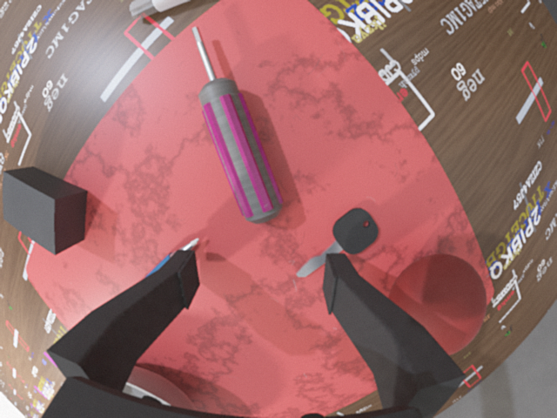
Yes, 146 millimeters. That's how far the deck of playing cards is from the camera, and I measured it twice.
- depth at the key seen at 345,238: 127 millimeters.
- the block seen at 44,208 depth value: 98 millimeters.
